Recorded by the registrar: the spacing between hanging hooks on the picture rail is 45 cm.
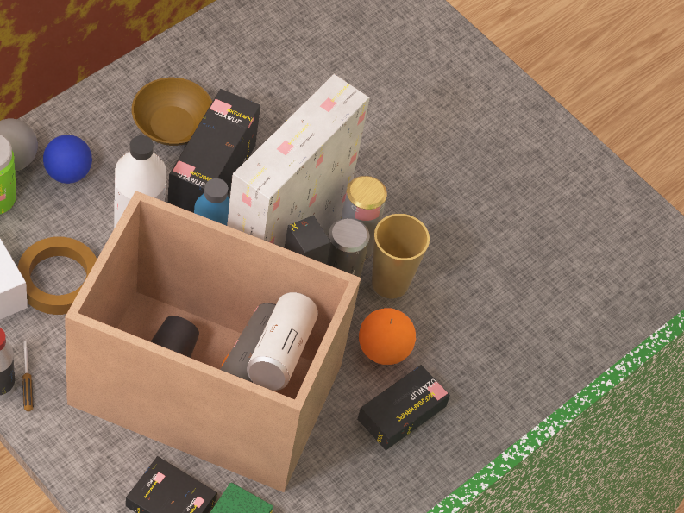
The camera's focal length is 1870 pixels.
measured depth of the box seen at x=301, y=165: 229 cm.
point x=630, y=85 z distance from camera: 371 cm.
